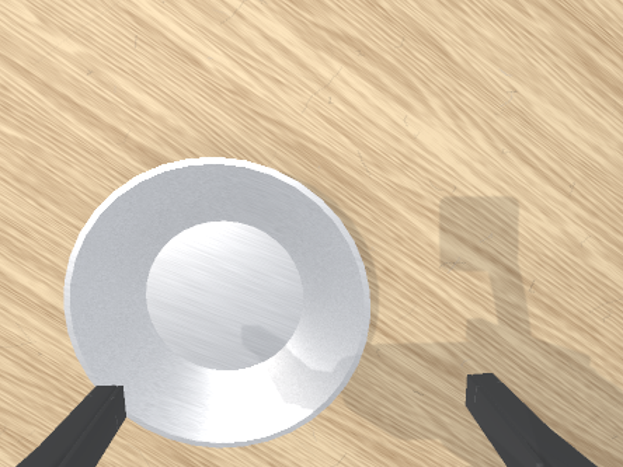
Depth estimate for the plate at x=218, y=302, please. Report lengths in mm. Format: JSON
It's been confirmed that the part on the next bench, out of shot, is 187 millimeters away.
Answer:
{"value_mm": 225}
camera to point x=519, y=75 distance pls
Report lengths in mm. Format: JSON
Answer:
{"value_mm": 209}
